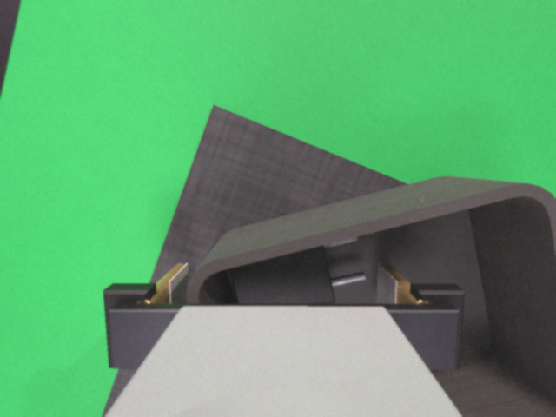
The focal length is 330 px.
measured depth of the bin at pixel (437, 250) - 166 millimeters
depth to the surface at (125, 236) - 171 millimeters
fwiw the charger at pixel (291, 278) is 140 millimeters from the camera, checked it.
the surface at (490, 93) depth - 156 millimeters
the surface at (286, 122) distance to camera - 159 millimeters
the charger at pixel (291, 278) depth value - 140 millimeters
